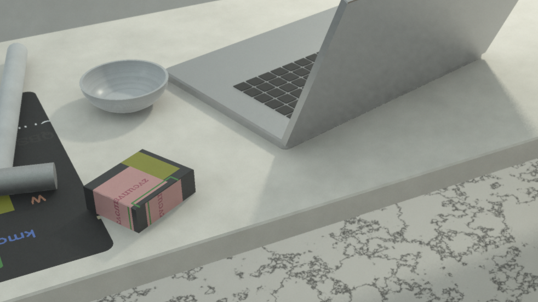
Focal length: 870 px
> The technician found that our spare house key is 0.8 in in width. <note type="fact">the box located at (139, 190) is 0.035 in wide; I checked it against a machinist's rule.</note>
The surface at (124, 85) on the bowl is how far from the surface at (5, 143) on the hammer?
about 7.2 in
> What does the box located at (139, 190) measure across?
That 0.035 in doesn't fit this picture. I'd estimate 3.5 in.
